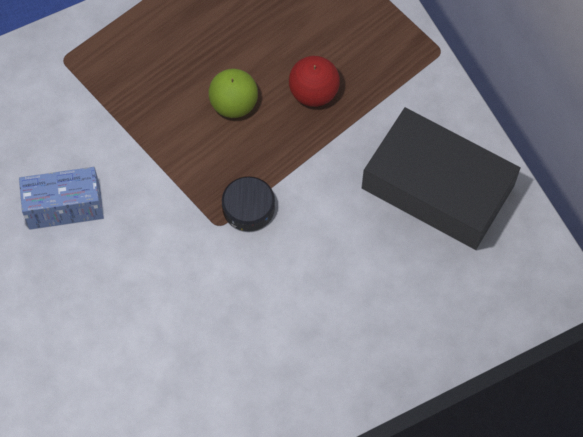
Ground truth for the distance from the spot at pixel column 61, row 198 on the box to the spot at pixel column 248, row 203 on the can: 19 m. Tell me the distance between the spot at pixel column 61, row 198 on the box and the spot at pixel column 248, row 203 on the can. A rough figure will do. Roughly 0.3 m. The 19 m figure must have the wrong number or unit.
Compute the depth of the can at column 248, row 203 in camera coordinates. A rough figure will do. about 2.2 m
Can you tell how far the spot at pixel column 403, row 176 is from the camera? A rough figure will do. about 2.2 m
